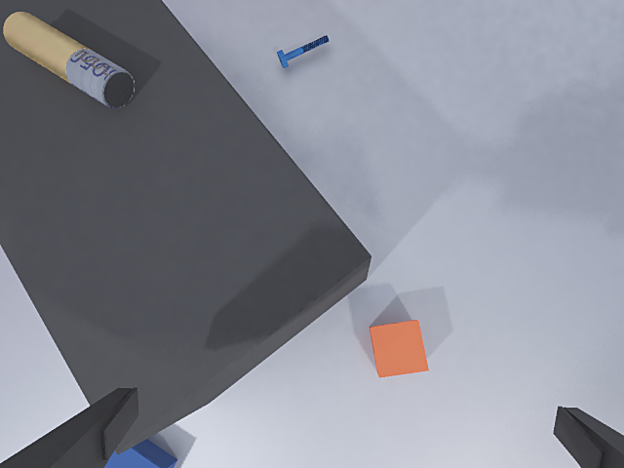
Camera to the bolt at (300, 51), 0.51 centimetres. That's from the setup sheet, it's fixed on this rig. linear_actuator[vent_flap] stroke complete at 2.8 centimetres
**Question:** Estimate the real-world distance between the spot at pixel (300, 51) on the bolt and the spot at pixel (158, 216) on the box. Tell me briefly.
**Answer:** approx 14.4 centimetres

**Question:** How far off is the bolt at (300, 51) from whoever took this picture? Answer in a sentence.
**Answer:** I think there's been a mix-up: it looks like 23.4 centimetres, not 0.51 centimetres.

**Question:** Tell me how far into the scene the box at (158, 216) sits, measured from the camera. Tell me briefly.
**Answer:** Around 14 centimetres.

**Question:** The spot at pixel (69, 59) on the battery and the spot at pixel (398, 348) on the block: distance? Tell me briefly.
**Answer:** Approximately 16.9 centimetres.

